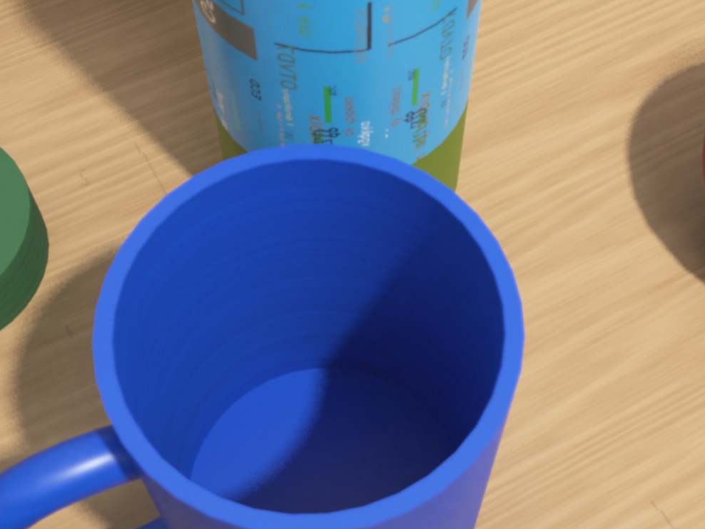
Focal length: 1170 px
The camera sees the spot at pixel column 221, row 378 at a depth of 25.4 cm.
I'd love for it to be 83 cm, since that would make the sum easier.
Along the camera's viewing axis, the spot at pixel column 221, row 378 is 25.4 cm out.
